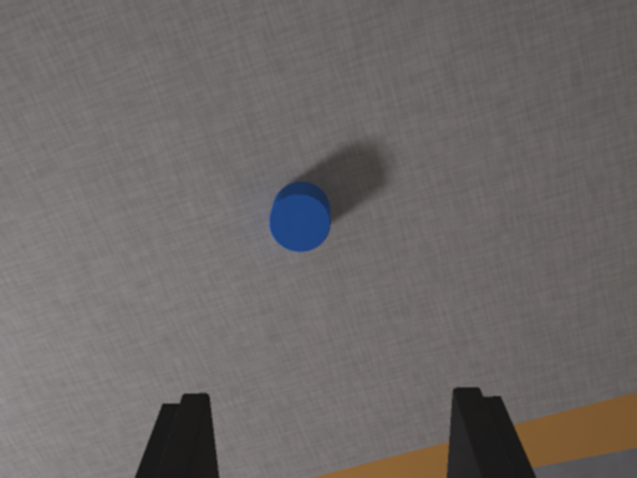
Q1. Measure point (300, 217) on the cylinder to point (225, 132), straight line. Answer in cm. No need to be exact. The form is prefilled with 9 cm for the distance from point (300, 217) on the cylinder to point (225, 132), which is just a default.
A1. about 7 cm

